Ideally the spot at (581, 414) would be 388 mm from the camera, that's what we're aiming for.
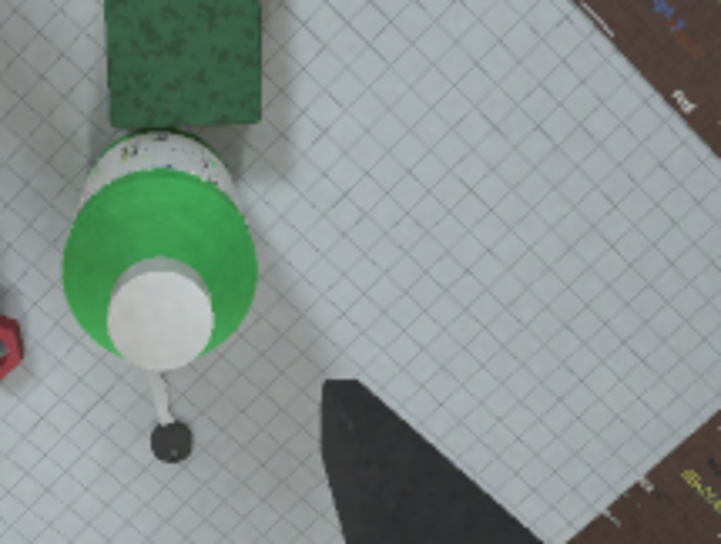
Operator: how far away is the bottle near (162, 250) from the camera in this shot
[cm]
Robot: 27.9 centimetres
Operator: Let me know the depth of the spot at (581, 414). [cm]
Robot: 47 centimetres
